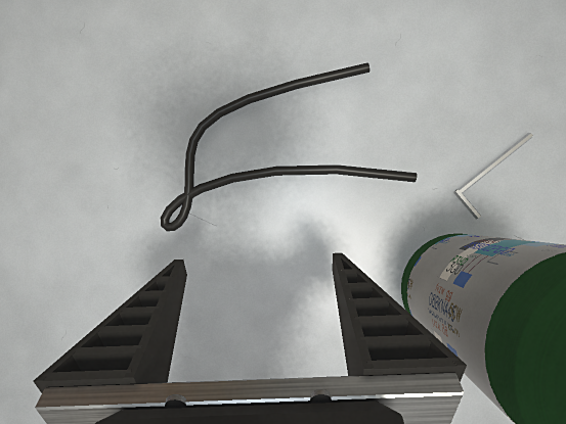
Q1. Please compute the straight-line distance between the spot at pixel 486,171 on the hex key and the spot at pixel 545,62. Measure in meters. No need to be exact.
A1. About 0.08 m, straight-line.

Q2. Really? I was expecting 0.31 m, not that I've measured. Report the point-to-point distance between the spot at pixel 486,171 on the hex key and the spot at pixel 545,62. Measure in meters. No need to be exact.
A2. I get 0.08 m.

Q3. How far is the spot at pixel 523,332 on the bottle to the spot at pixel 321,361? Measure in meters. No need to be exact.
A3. About 0.15 m apart.

